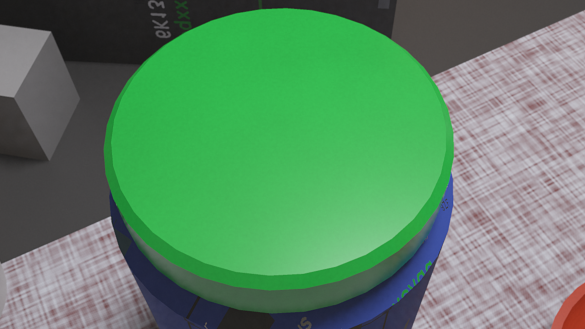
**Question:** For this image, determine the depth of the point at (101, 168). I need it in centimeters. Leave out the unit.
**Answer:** 27.5

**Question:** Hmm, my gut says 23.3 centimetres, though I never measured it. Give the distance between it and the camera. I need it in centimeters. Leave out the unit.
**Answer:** 27.5

